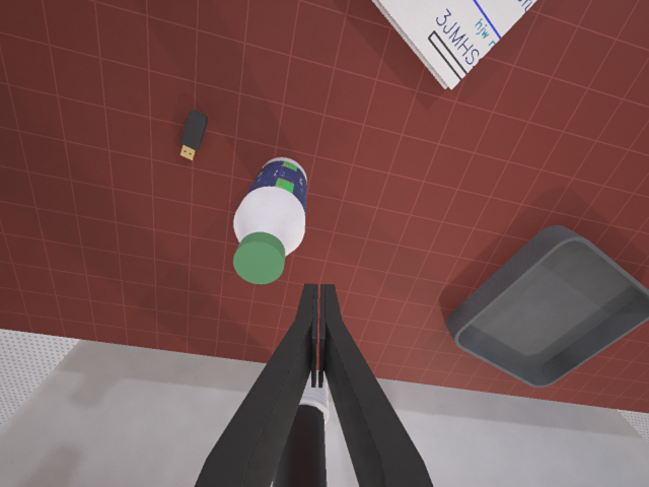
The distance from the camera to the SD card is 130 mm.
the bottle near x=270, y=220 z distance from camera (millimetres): 195
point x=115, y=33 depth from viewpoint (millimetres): 260
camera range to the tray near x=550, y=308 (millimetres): 425
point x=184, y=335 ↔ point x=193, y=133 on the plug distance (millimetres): 284
